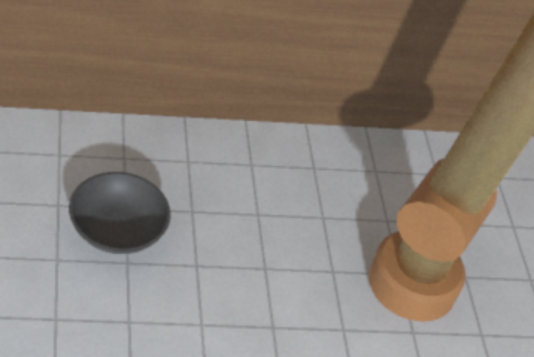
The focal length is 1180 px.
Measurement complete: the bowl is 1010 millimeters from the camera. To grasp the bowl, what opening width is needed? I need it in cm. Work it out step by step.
Distance = 101.0 cm (your figure)
Edges: (69, 212), (170, 212)
Apparent span = 170 - 69 = 101 px
Physical span = distance * apparent span / focal length = 101.0 * 101 / 1180 = 8.6 cm
